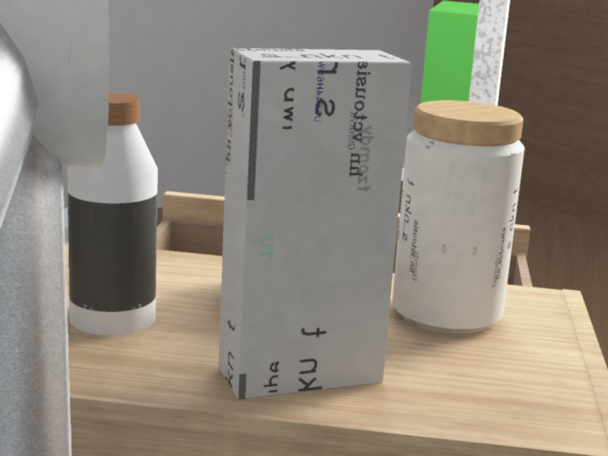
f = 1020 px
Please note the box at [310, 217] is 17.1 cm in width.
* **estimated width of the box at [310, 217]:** 17.1 cm
